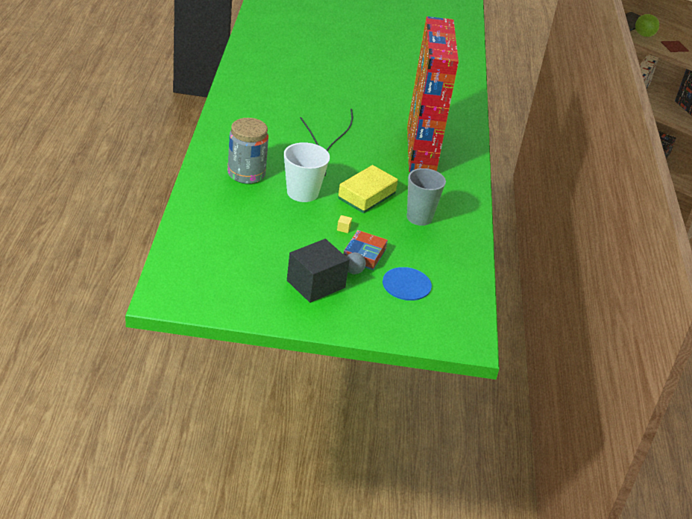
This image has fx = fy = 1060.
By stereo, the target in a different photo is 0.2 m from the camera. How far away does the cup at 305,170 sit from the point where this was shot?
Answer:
~2.1 m
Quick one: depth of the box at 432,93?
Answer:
~2.1 m
